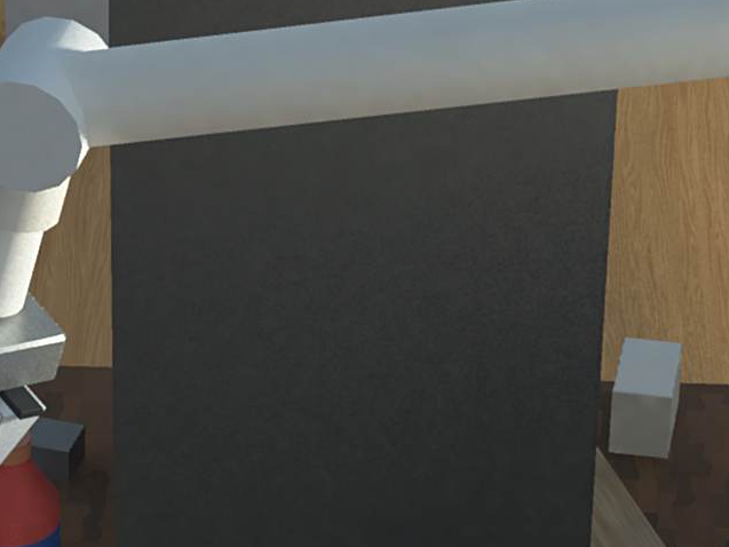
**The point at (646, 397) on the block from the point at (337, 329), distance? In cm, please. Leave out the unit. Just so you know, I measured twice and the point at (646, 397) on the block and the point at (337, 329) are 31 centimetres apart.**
31

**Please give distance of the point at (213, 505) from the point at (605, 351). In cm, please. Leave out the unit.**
119

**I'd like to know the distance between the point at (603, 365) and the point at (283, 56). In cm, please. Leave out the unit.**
154

